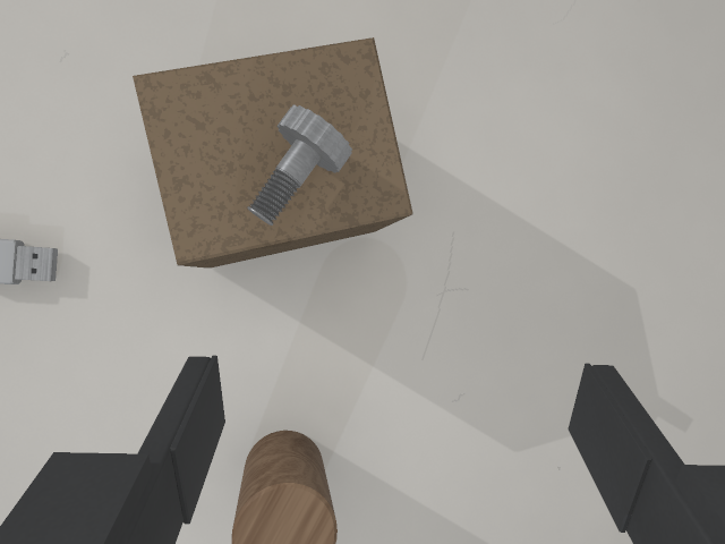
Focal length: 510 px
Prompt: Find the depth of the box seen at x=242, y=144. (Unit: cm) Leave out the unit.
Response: 13.9

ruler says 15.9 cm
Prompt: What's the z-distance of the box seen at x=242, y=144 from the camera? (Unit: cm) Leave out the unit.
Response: 15.9

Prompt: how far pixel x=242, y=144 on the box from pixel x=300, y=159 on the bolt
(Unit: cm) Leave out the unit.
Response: 2.4

